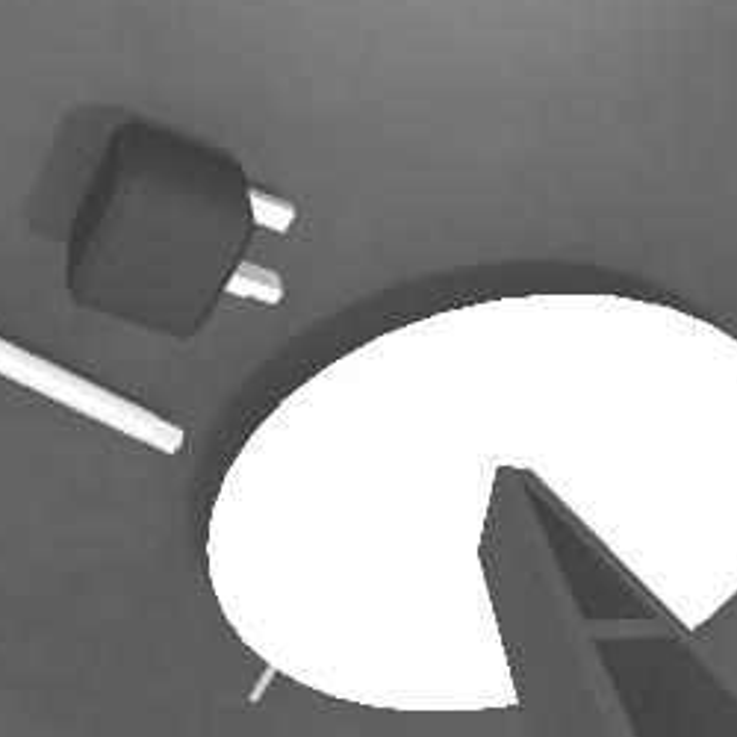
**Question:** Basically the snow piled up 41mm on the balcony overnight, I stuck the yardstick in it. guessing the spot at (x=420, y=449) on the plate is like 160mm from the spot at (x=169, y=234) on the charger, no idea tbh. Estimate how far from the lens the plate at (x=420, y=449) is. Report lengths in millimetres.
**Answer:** 337

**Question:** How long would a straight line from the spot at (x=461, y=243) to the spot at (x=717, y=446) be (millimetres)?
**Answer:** 111

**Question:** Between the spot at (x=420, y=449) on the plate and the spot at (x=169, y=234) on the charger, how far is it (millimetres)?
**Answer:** 131

